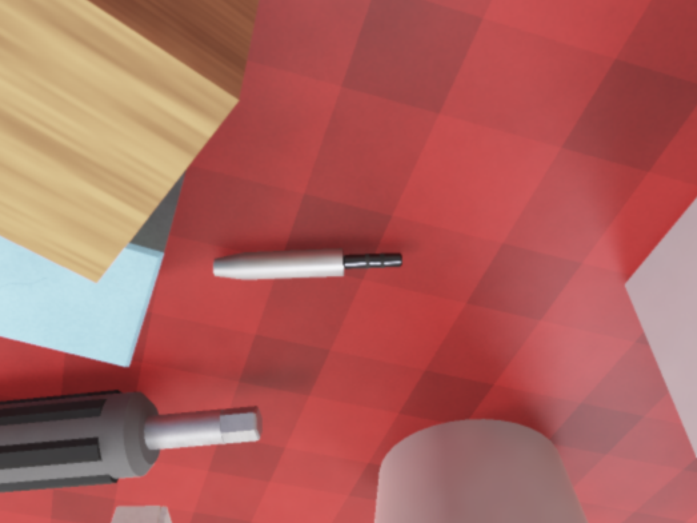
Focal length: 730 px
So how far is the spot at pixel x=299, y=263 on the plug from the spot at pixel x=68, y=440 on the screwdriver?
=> 83 mm
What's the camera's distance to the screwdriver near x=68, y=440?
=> 193 mm
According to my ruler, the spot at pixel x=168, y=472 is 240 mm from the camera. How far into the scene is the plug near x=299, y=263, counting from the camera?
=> 171 mm
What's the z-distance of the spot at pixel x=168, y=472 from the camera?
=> 240 mm
